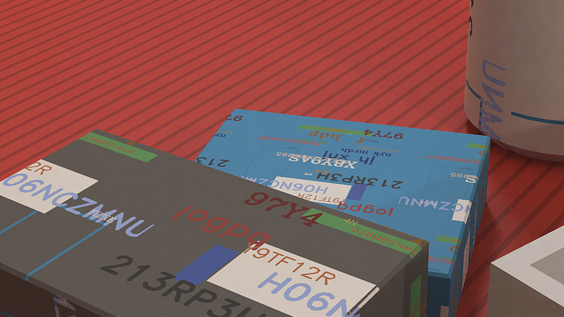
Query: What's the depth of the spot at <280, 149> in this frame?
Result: It's roughly 0.334 m from the lens.
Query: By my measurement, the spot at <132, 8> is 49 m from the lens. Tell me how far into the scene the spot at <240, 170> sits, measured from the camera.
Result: About 0.322 m from the camera.
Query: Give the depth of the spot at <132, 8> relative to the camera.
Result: 49 m can't be right. It looks like about 0.52 m.
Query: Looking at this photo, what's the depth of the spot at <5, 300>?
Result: I'd estimate 0.218 m.
